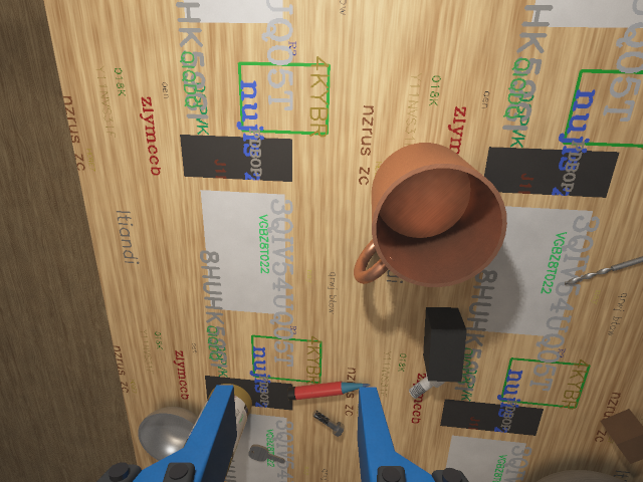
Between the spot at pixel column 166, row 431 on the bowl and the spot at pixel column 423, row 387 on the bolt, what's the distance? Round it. Approx. 32 cm.
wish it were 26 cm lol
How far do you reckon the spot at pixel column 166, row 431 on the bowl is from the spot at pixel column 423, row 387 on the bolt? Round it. Approx. 32 cm.
